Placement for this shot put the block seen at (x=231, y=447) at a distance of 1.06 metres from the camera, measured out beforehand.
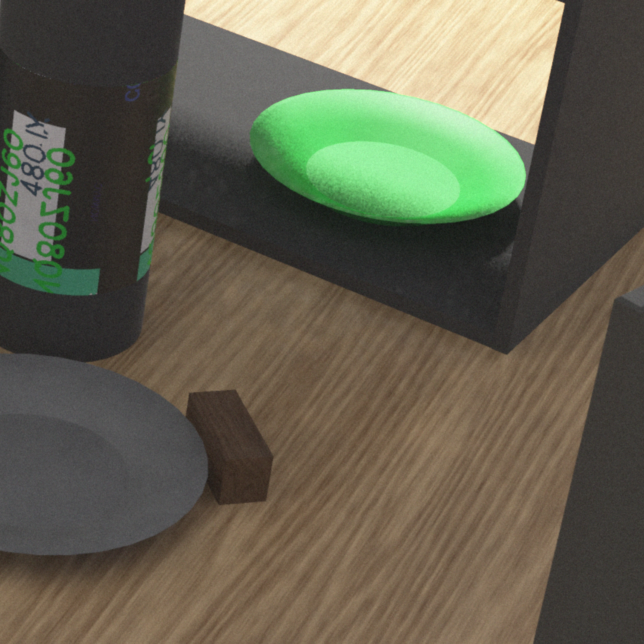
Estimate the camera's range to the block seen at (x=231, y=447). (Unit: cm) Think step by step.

Depth = 106.0 cm (your figure)
Answer: 106.0 cm
